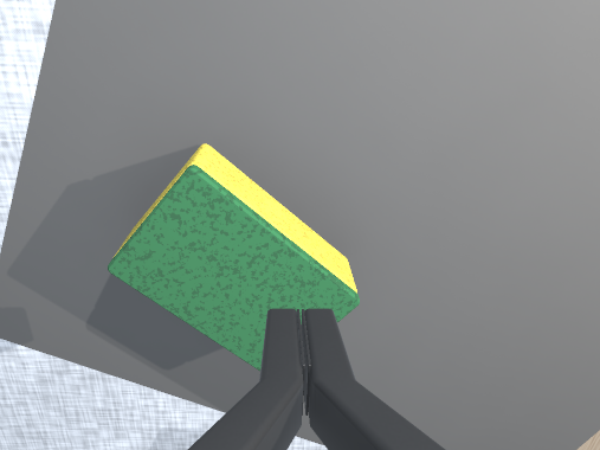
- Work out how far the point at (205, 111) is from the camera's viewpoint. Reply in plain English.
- Roughly 7.5 inches from the viewpoint.
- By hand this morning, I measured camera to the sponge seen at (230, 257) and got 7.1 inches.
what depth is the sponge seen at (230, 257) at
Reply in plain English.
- 7.1 inches from the camera.
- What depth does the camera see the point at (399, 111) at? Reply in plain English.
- Depth: 7.8 inches.
